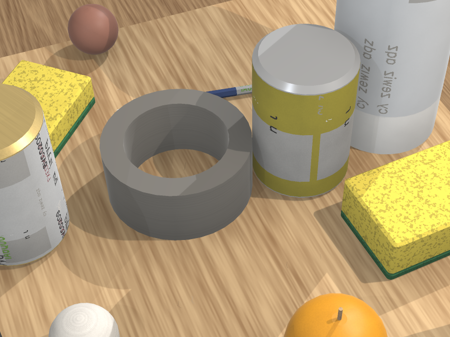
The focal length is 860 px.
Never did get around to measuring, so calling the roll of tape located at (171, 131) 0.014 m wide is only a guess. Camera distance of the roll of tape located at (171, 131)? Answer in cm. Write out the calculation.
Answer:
Physical span ≈ 10.5 cm
Edge pixels: (102, 164), (251, 164)
Span in pixels = 251 - 102 = 149 px
Distance = focal length * physical span / span in pixels = 860 * 10.5 / 149 = 60.6 cm
